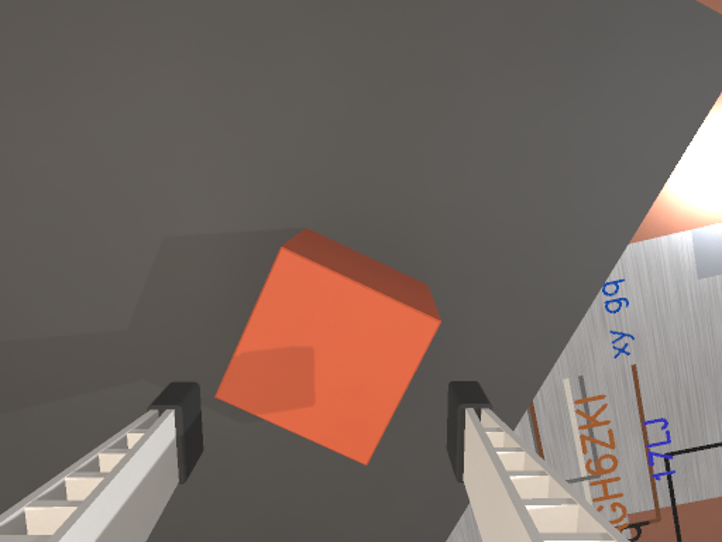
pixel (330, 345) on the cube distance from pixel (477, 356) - 9.4 centimetres
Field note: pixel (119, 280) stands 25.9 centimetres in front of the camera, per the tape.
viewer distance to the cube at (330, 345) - 19.5 centimetres
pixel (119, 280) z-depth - 25.9 centimetres
